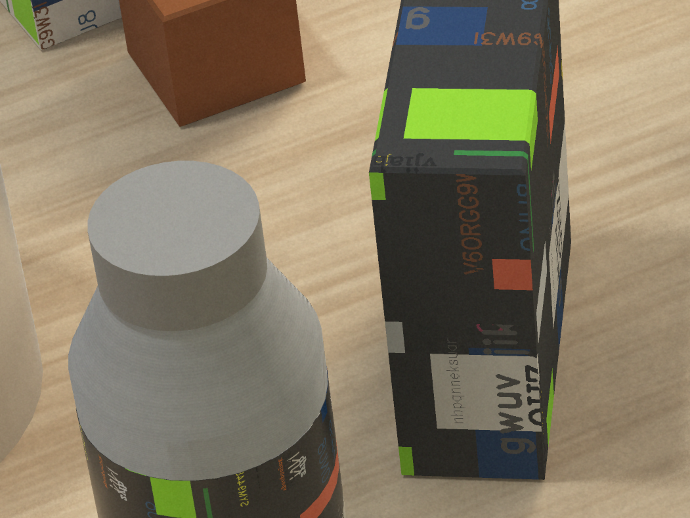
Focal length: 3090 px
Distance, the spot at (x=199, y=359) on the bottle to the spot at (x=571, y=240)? They're about 16 centimetres apart.
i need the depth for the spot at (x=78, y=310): The spot at (x=78, y=310) sits about 67.2 centimetres away.
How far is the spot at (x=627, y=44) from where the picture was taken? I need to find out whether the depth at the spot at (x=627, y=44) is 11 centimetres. Around 72.4 centimetres.
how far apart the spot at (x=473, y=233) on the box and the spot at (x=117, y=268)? That's roughly 8.2 centimetres.
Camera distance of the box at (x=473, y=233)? It's 57.9 centimetres away.
